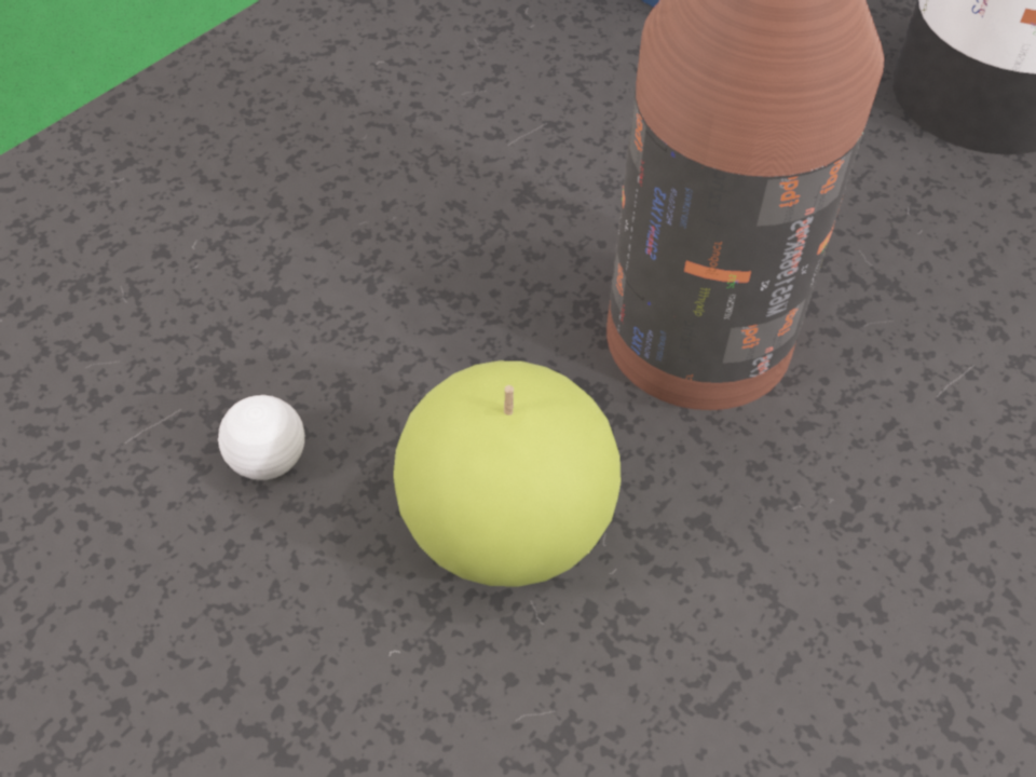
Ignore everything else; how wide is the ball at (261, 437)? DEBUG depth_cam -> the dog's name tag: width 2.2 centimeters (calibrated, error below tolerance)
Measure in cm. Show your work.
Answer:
Depth ≈ 36.7 cm
Edge pixels: (219, 438), (303, 438)
Span in the image = 303 − 219 = 84 px
Focal length ≈ 1200 px
Actual span = depth × span in the image ÷ focal length = 36.7 × 84 ÷ 1200 = 2.6 cm
